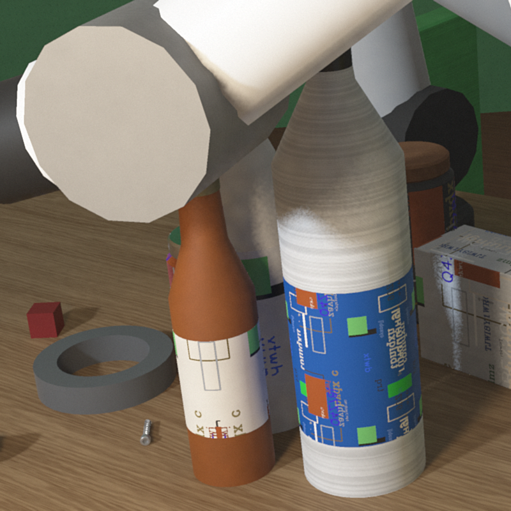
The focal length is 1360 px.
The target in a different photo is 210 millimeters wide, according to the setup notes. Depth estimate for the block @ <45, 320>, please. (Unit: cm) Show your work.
Physical size ≈ 3.0 cm
Edges: (27, 321), (62, 319)
Size in pixels = √((62 - 27)² + (321 - 319)²) = 35 px
Depth = focal length · physical size / size in pixels = 1360 · 3.0 / 35 = 116.6 cm
